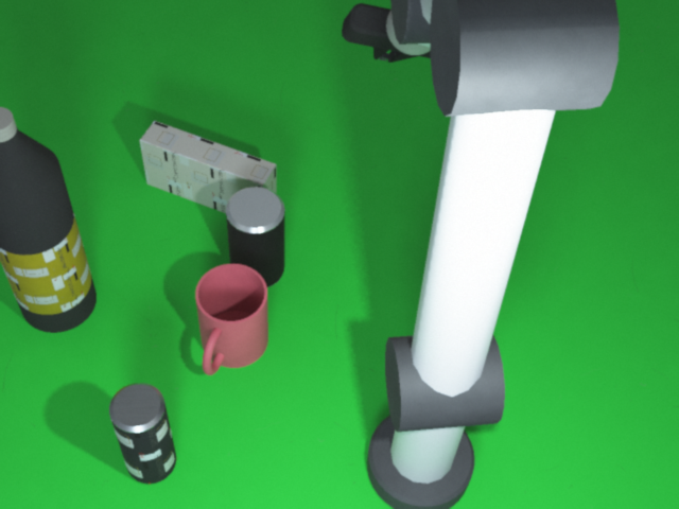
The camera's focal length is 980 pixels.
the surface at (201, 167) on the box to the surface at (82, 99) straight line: 11 inches.
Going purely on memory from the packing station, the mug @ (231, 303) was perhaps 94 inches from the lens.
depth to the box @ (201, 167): 47 inches.
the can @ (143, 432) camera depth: 36 inches.
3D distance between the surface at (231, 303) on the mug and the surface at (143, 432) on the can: 10 inches.
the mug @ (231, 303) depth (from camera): 45 inches.
